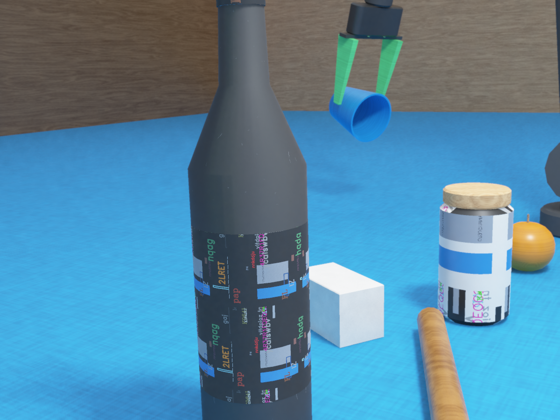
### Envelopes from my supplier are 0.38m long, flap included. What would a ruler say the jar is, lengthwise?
Looks like 0.137m.

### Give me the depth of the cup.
Roughly 1.192m.

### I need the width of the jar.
It measures about 0.067m.

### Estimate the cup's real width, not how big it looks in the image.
Roughly 0.097m.

